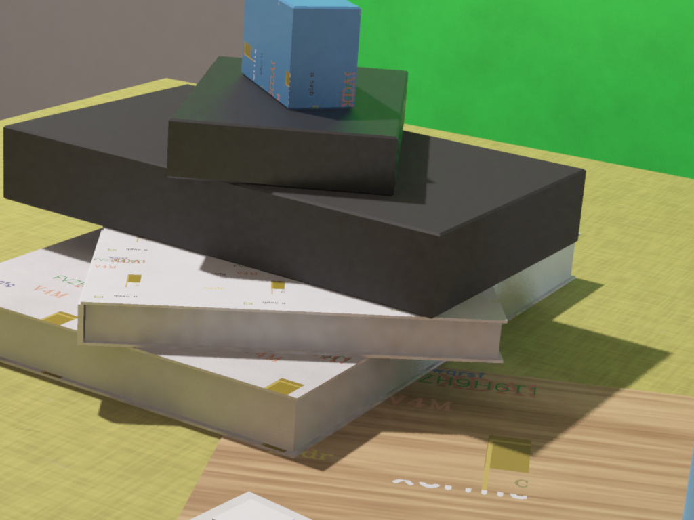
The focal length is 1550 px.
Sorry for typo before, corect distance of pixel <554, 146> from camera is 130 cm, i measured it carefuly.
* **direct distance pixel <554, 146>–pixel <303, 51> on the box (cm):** 64.7
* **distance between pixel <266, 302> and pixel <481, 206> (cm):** 10.1
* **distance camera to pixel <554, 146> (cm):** 130
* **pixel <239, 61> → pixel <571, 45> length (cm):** 54.8
